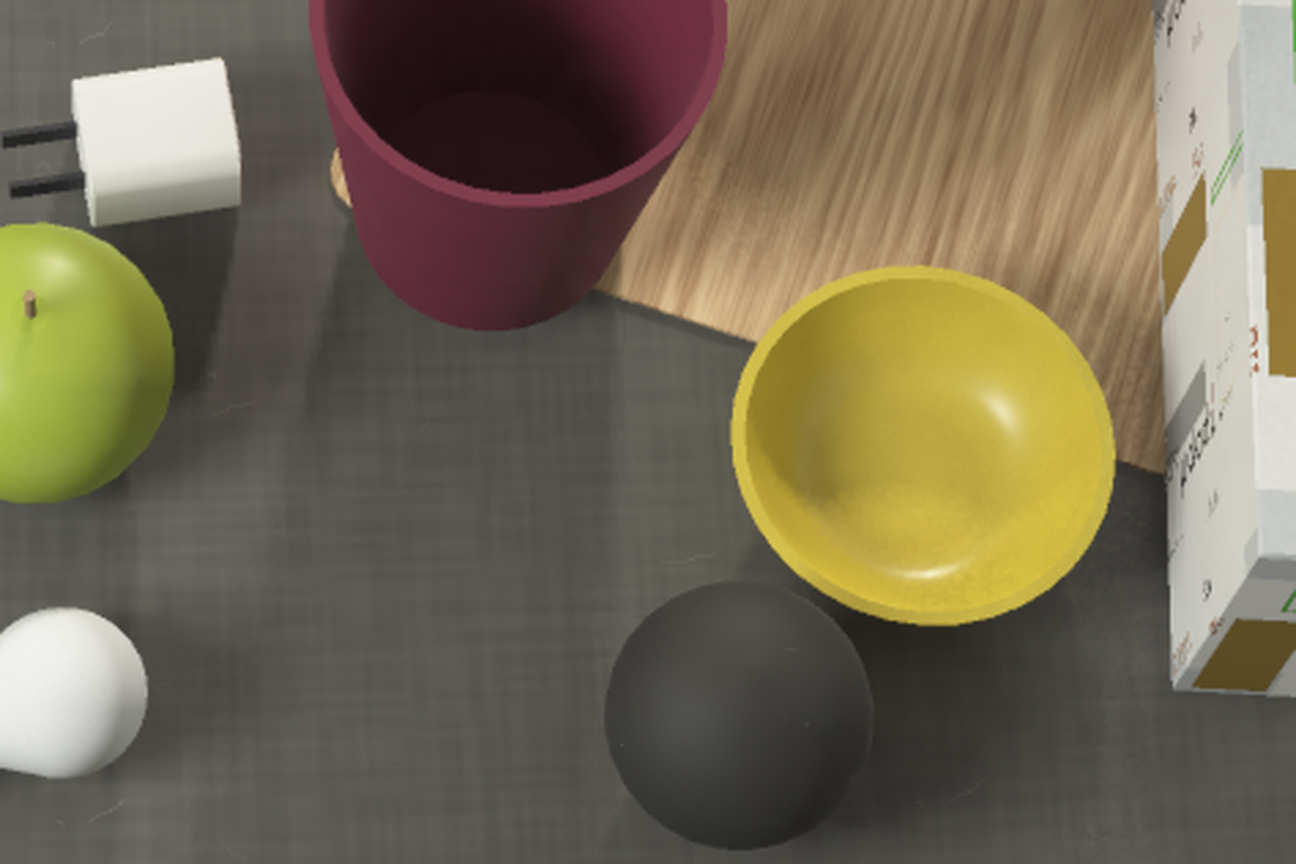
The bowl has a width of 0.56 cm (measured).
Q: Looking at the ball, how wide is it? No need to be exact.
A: 6 cm
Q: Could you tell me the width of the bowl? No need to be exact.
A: Roughly 8 cm. The 0.56 cm figure must have the wrong number or unit.
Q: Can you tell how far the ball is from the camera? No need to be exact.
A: 94 cm
